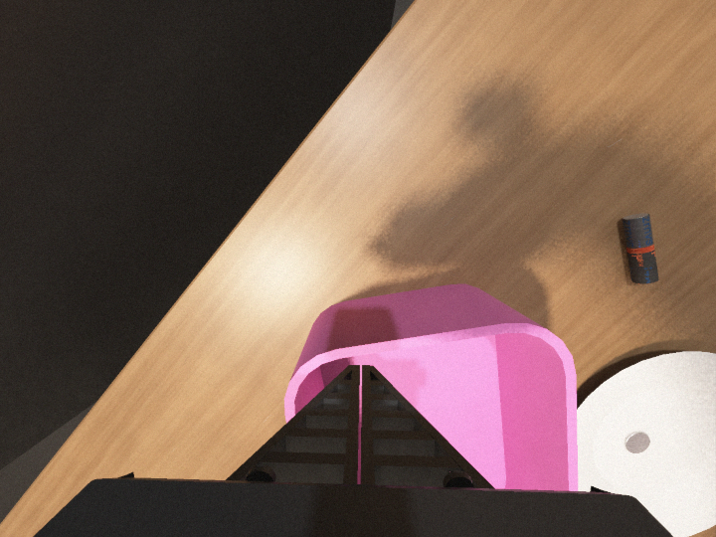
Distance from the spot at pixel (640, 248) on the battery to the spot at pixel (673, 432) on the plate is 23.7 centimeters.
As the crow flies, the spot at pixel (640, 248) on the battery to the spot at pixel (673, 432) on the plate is 23.7 centimeters.
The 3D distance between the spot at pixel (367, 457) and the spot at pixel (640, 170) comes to 37.2 centimeters.
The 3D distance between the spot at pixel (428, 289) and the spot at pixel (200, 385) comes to 28 centimeters.
